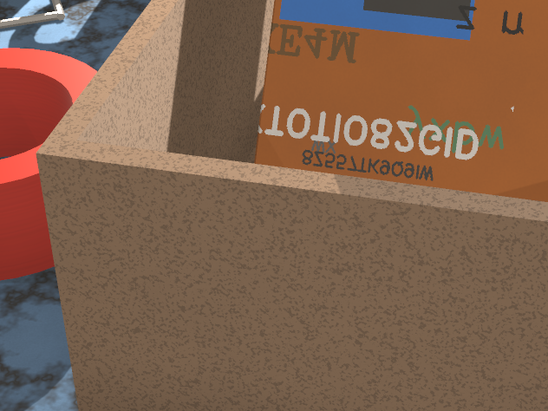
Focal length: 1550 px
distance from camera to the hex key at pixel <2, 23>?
82.8 centimeters
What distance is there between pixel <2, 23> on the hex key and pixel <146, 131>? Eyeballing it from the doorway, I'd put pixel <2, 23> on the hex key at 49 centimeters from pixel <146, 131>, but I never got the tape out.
27.2 centimeters
